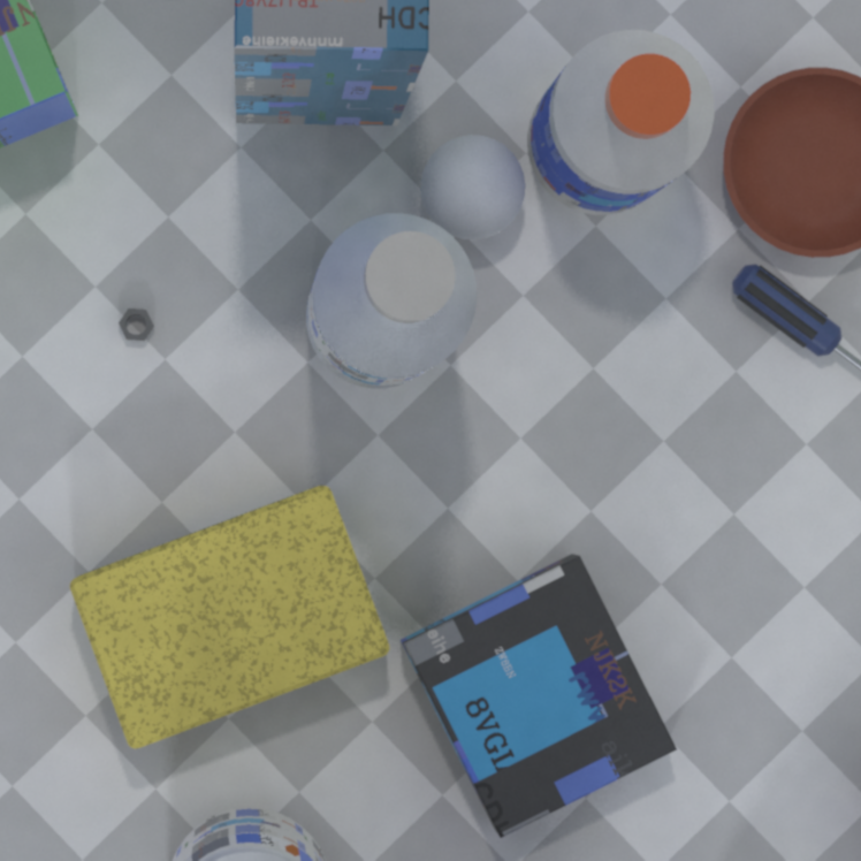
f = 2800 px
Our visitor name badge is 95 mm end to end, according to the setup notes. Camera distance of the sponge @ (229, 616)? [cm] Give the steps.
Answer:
Actual size ≈ 11.2 cm
Edge pixels: (99, 665), (359, 567)
Size in pixels = √((359 - 99)² + (665 - 567)²) = 278 px
Distance = focal length · actual size / size in pixels = 2800 · 11.2 / 278 = 112.8 cm
